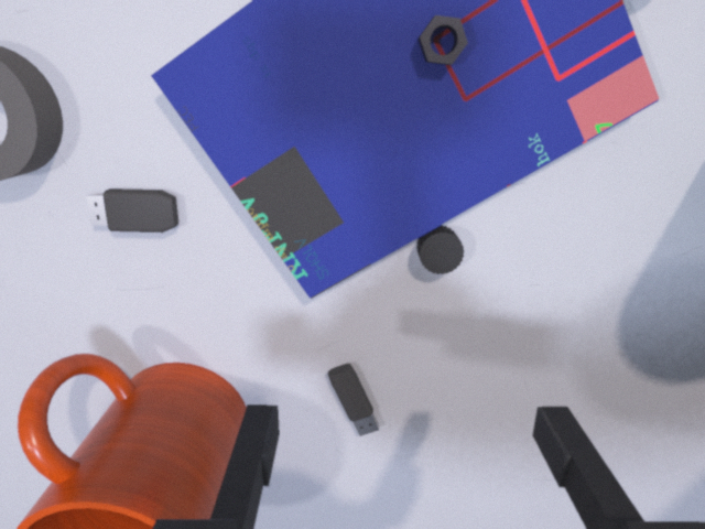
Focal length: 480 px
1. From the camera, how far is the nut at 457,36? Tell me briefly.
That's 18.1 cm.
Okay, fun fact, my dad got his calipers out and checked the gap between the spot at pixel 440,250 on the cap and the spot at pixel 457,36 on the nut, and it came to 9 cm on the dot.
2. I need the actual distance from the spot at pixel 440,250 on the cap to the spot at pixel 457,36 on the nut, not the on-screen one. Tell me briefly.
Straight line: 9 cm.
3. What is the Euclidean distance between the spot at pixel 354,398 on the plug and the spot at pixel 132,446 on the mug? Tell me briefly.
Straight line: 11 cm.
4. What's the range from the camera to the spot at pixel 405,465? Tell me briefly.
Depth: 28.5 cm.
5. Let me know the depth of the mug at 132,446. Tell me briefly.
It's 20.1 cm away.
